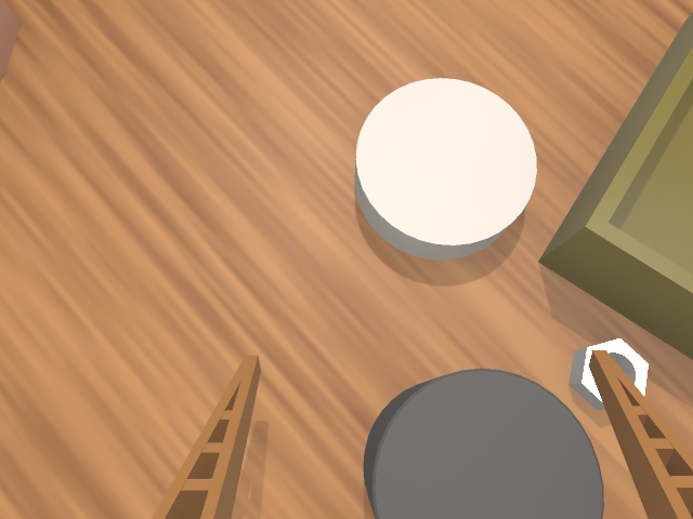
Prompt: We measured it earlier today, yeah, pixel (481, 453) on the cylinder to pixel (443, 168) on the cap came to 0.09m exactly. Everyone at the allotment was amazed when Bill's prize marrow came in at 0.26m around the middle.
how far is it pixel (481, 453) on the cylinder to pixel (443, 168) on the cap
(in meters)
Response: 0.09m

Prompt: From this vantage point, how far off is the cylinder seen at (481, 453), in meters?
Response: 0.13m

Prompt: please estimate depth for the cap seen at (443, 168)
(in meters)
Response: 0.18m

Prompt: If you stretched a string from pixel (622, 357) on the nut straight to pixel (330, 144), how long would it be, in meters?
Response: 0.12m

